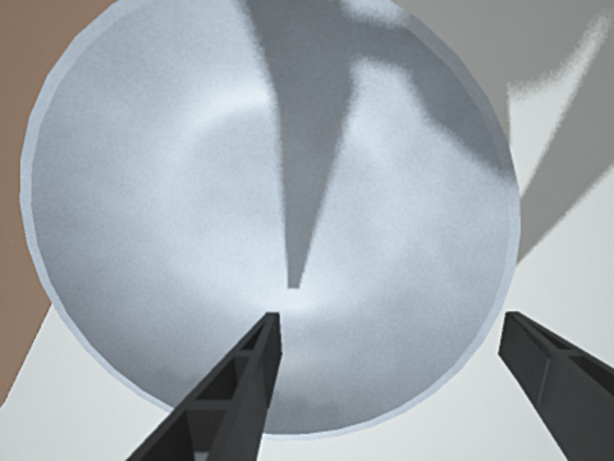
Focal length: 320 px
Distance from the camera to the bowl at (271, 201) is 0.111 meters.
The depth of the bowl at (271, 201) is 0.111 meters.
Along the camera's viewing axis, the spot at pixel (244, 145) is 0.106 meters out.
